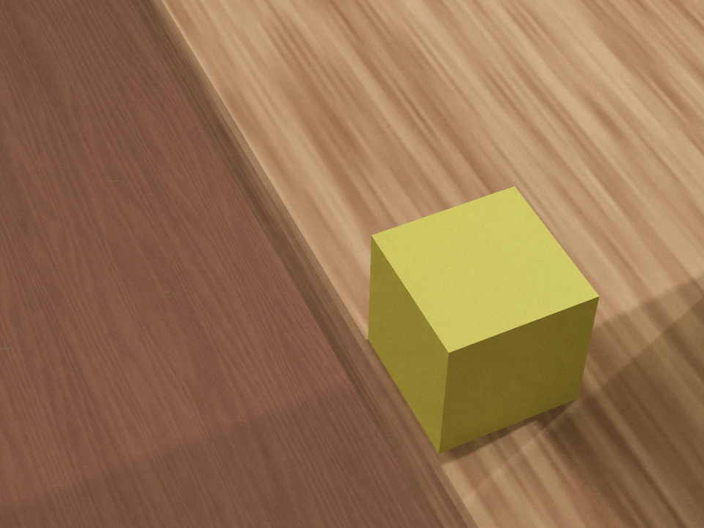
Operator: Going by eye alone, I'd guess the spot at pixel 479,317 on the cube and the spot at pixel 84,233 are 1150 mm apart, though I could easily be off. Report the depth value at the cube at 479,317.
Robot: Approximately 417 mm.
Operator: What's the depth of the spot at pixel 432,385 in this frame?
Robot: Maybe 429 mm.
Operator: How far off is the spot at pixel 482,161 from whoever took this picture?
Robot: The depth is 526 mm.
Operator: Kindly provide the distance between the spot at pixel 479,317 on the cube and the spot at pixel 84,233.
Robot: Just about 1324 mm.
